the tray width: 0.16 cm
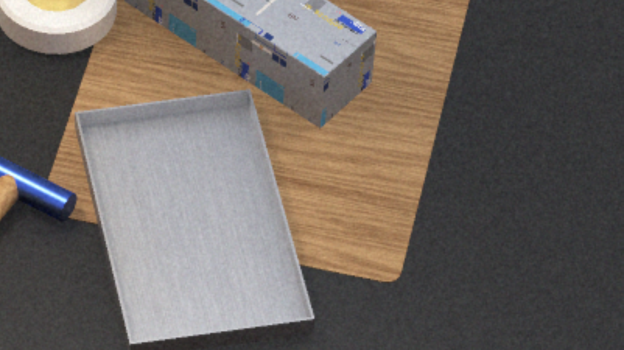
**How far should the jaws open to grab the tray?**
That 0.16 cm doesn't fit this picture. I'd estimate 0.16 meters.

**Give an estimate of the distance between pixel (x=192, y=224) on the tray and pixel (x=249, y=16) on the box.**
Around 0.2 meters

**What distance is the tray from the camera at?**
Around 3.12 meters

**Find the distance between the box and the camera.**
Around 3.19 meters

